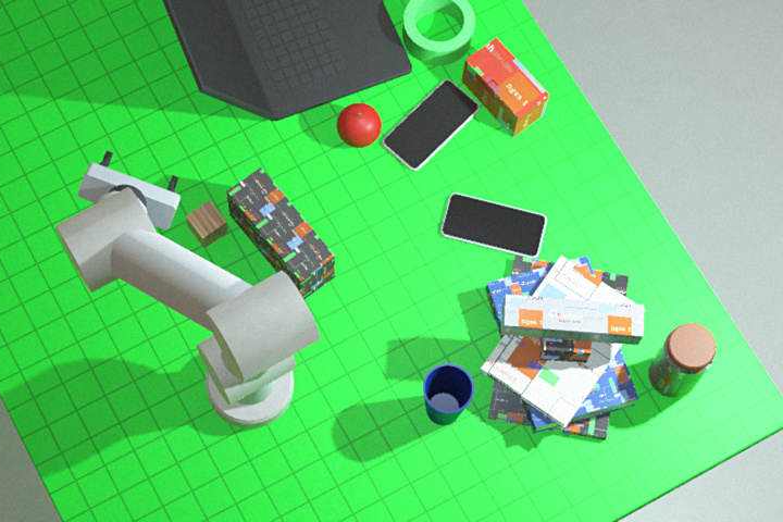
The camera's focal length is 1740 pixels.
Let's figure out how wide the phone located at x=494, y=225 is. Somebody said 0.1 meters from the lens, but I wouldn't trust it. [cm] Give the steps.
Distance: about 256.4 cm
Endpoints: (488, 247), (499, 204)
Span in the image = sqrt((499 - 488)^2 + (247 - 204)^2) = 44 px
Actual span = distance * span in the image / focal length = 256.4 * 44 / 1740 = 6.5 cm
